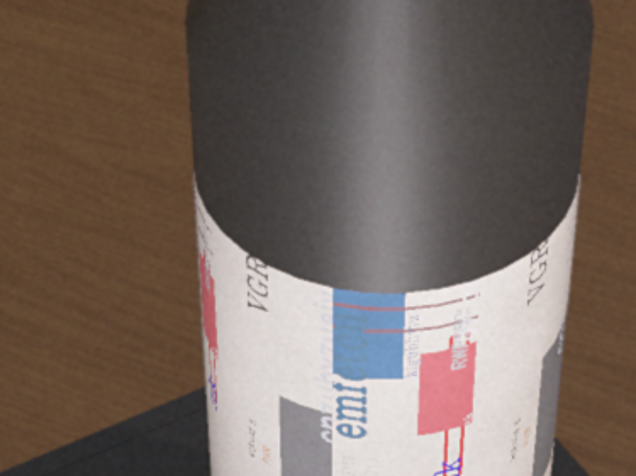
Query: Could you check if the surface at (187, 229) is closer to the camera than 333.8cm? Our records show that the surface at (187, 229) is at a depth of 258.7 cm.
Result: Yes.
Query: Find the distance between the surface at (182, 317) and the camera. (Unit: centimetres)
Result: About 248cm.
